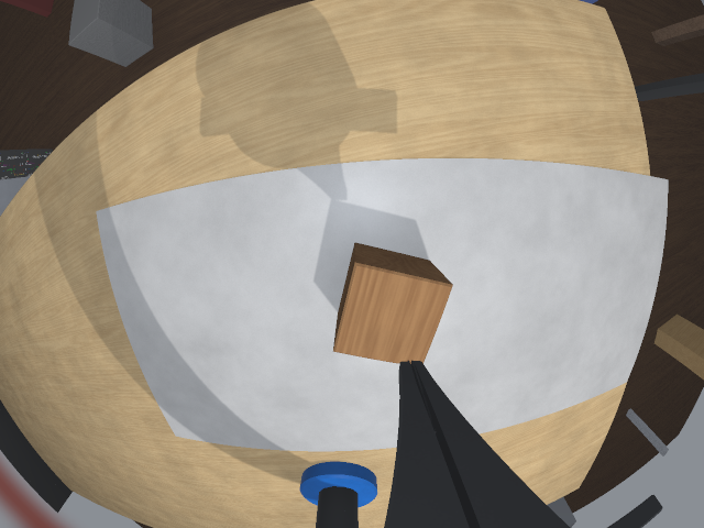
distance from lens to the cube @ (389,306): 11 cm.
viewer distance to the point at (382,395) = 17 cm.
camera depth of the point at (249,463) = 20 cm.
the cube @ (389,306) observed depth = 11 cm.
